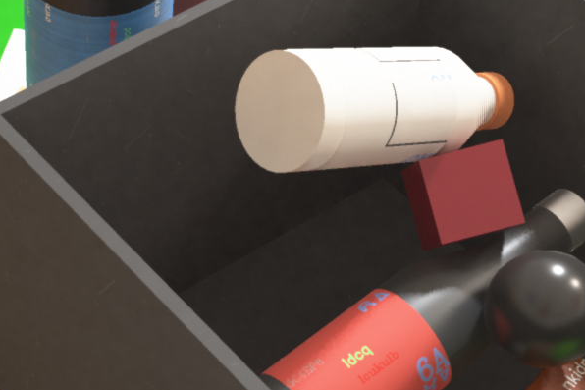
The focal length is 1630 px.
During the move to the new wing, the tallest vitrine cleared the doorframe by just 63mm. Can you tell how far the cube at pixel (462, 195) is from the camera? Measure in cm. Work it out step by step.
Actual span ≈ 5.3 cm
Edges: (411, 208), (513, 181)
Span in the image = √((513 - 411)² + (208 - 181)²) = 106 px
Distance = focal length × actual span / span in the image = 1630 × 5.3 / 106 = 81.5 cm
